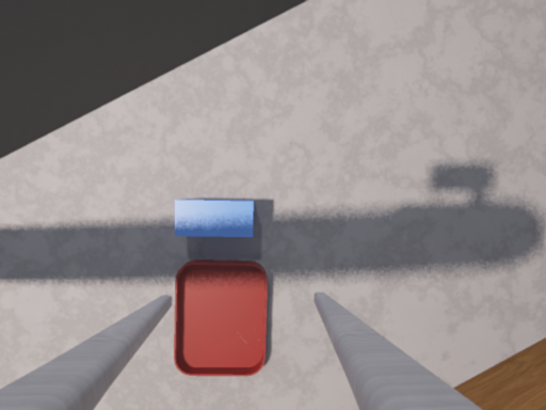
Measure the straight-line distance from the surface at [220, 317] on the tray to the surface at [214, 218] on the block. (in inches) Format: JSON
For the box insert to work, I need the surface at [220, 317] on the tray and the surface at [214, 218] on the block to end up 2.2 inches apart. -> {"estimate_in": 5.7}
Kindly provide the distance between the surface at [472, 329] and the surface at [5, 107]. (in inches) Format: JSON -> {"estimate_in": 66.2}
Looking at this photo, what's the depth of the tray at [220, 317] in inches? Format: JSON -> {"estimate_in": 16.4}
